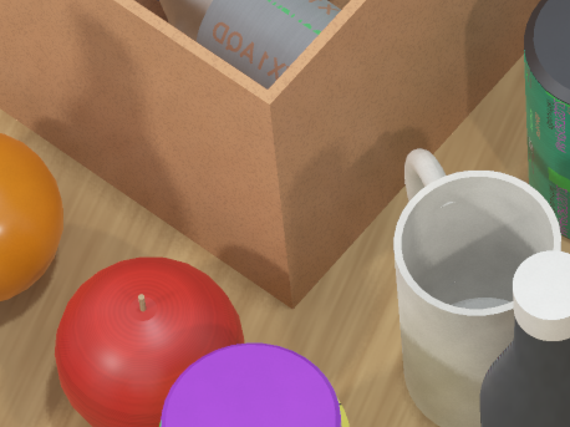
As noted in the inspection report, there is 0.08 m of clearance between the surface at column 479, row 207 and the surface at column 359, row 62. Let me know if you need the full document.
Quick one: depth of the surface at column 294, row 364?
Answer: 2.29 m
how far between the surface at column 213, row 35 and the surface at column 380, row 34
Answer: 0.13 m
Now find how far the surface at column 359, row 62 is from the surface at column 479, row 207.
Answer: 0.08 m
